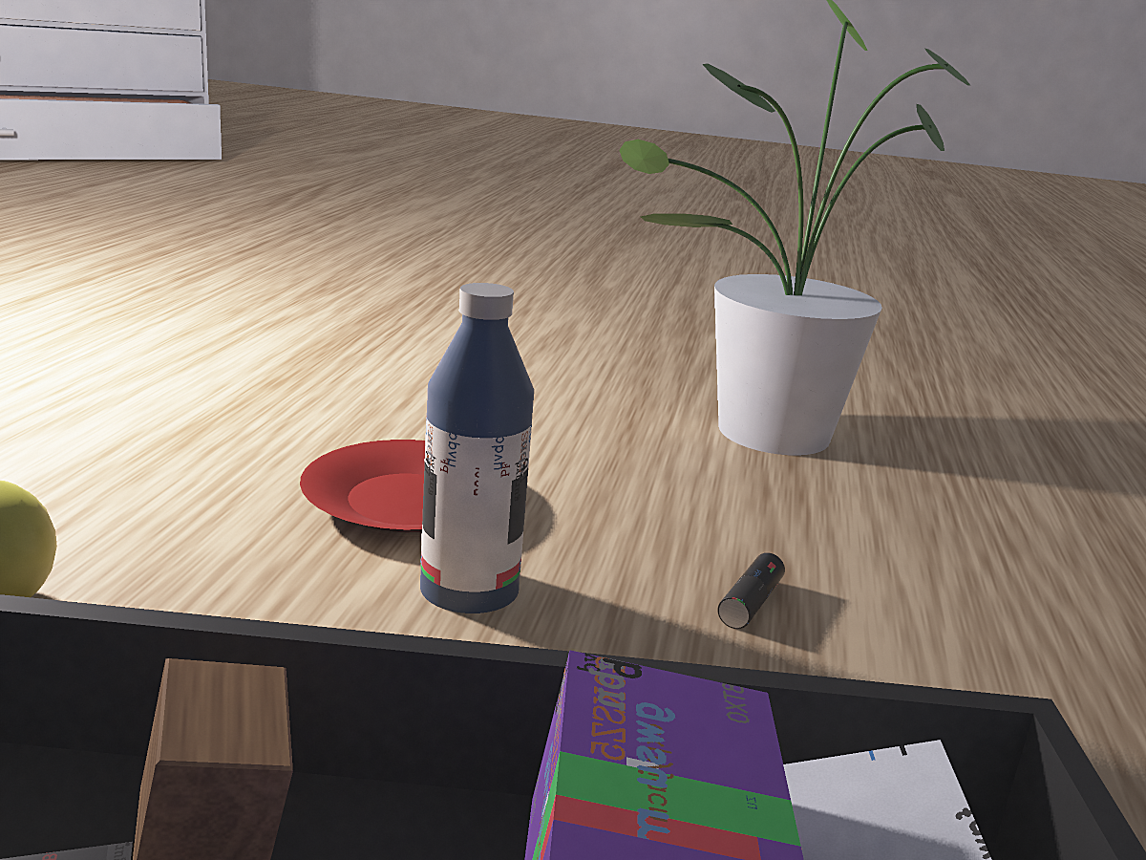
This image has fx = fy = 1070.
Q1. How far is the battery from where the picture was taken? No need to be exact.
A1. approx. 65 centimeters

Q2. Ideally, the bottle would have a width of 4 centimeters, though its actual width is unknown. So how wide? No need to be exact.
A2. approx. 6 centimeters

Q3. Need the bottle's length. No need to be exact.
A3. approx. 20 centimeters

